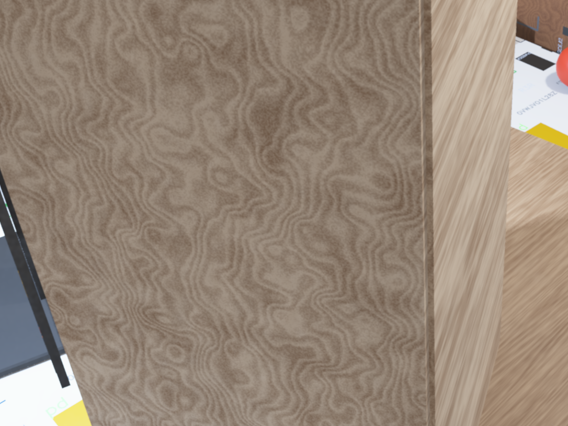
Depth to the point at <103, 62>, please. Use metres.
The camera depth at the point at <103, 62> is 0.512 m.

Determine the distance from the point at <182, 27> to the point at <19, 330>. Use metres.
The point at <182, 27> and the point at <19, 330> are 0.608 m apart.

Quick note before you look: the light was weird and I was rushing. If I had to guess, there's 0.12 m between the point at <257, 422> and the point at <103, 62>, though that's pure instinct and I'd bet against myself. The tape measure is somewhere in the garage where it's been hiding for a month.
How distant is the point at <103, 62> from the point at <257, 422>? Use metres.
Taking depth into account, the point at <257, 422> and the point at <103, 62> are 0.286 m apart.

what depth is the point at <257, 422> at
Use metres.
The z-distance from the camera to the point at <257, 422> is 0.669 m.

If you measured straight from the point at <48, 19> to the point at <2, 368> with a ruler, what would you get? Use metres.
Straight-line distance, the point at <48, 19> to the point at <2, 368>: 0.545 m.

